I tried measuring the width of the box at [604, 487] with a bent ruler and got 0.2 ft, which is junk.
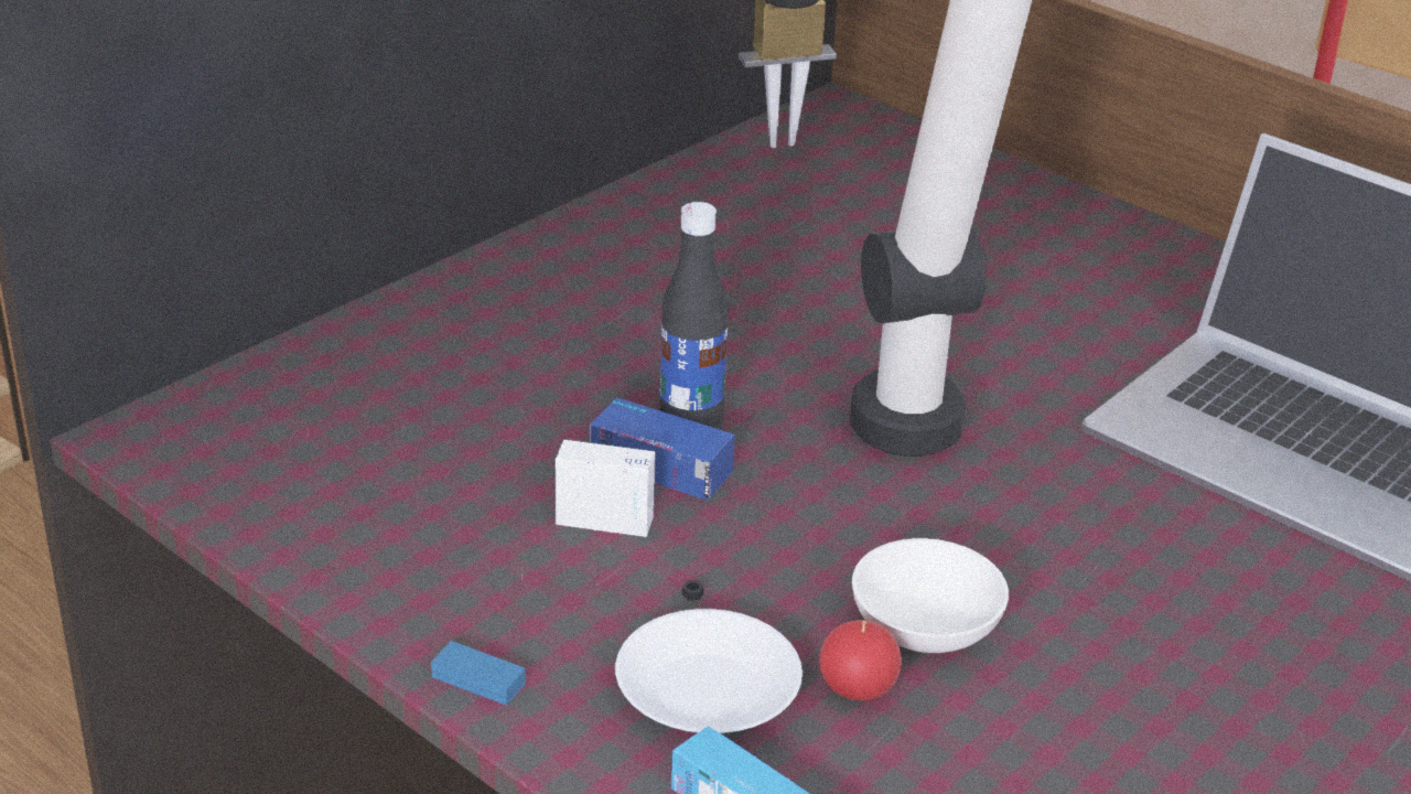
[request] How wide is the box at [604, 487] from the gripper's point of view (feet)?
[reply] 0.3 ft wide.
